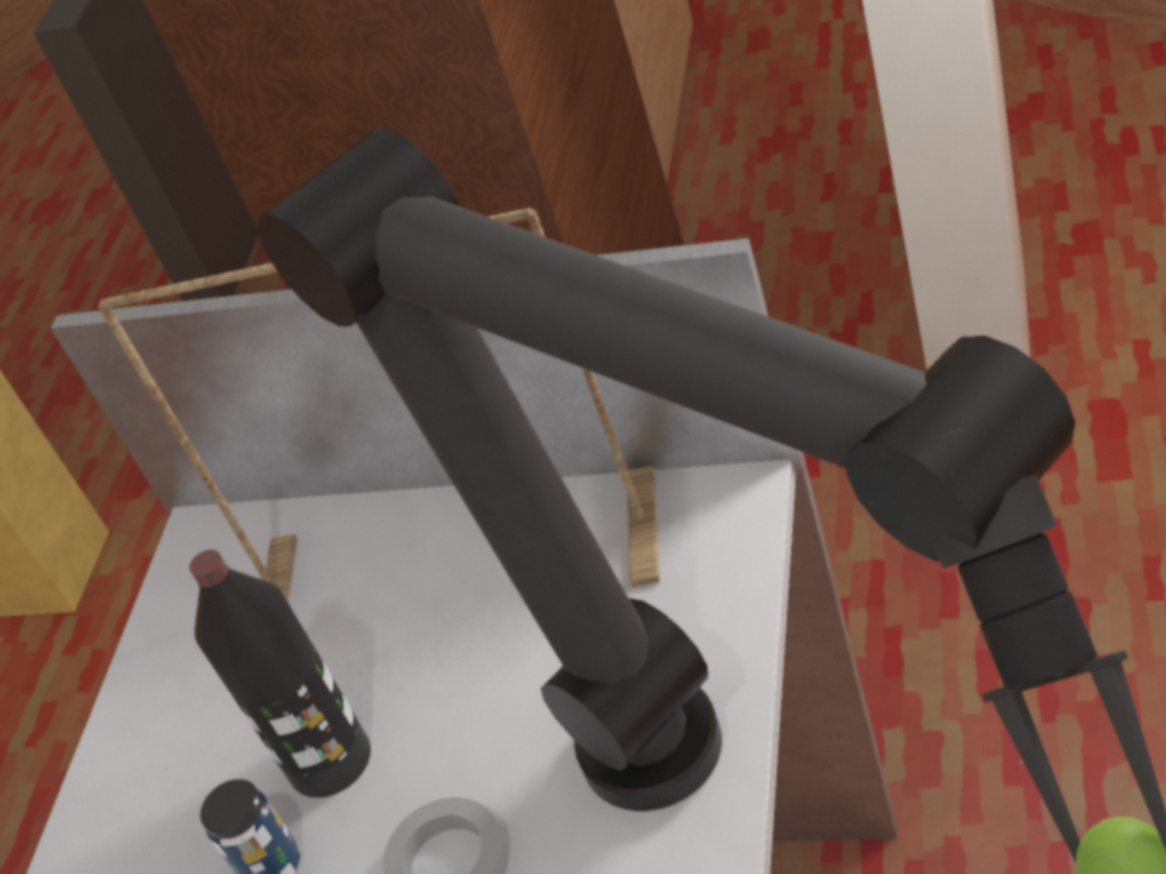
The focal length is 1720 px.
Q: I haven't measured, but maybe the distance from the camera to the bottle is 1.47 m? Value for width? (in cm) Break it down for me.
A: Distance from the camera ≈ 159.0 cm
Edge pixels: (232, 697), (312, 644)
Apparent size = √((312 - 232)² + (697 - 644)²) = 96 px
True size = distance from the camera · apparent size / focal length = 159.0 · 96 / 1720 = 8.9 cm
